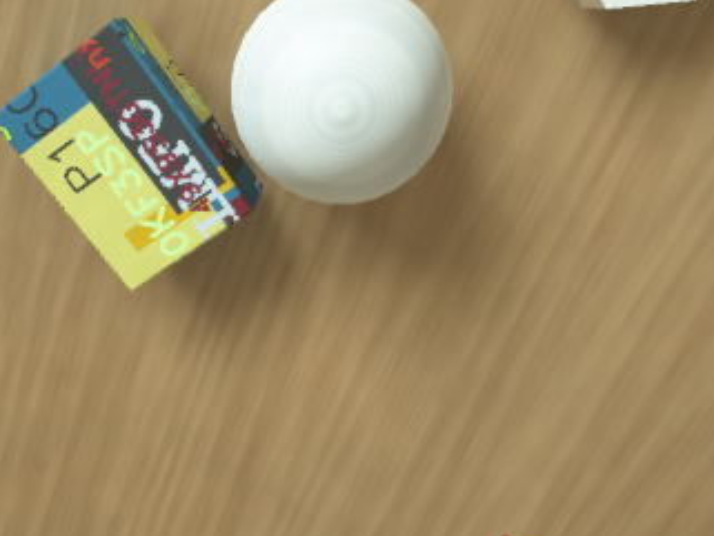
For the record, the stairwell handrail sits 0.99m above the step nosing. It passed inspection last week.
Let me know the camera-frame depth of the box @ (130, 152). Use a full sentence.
The camera is separated from the box @ (130, 152) by 0.198m.
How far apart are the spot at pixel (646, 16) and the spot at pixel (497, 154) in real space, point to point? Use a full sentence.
From the spot at pixel (646, 16) to the spot at pixel (497, 154) it is 0.055m.
